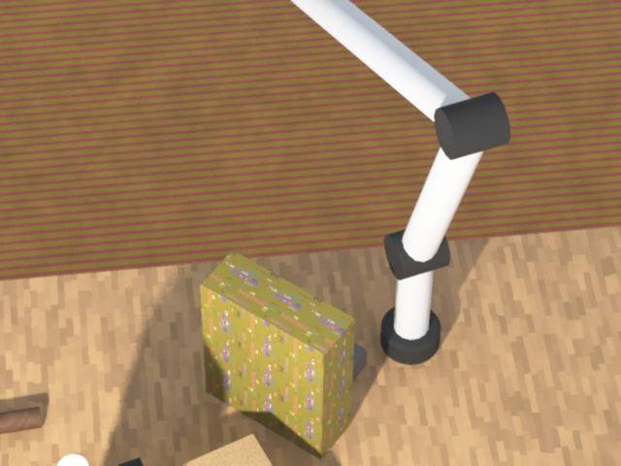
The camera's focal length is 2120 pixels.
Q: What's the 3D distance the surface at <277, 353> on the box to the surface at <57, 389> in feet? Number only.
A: 1
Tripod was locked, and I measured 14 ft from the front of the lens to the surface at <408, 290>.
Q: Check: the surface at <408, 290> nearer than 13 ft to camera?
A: No
